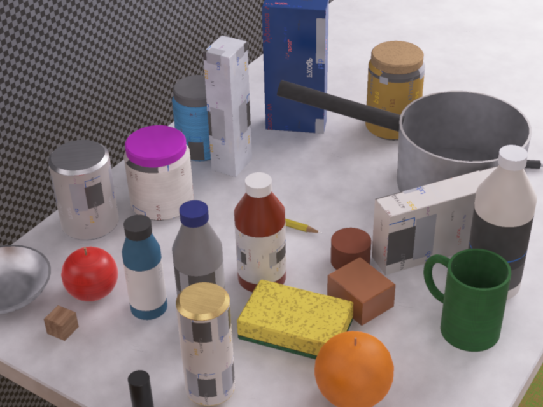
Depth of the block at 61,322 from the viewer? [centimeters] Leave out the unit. 106
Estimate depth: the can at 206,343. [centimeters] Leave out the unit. 93.2
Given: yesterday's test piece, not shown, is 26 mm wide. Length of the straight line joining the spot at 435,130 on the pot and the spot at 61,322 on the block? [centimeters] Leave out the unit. 58.5
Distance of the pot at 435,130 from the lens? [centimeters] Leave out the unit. 132.9
